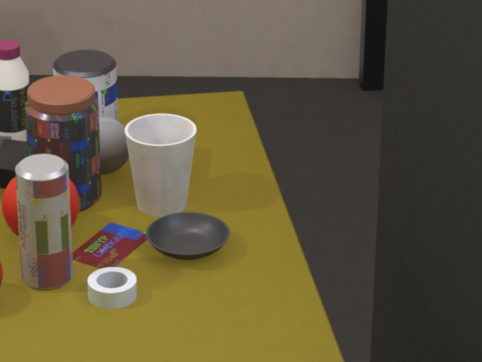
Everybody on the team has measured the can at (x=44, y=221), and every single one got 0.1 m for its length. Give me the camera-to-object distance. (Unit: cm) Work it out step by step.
Real span ≈ 10.0 cm (as stated)
Opposite edges: (41, 154), (47, 289)
Span in pixels = sqrt((47 - 41)^2 + (289 - 154)^2) = 135 px
Focal length ≈ 1650 px
Depth = focal length * real span / span in pixels = 1650 * 10.0 / 135 = 122.2 cm
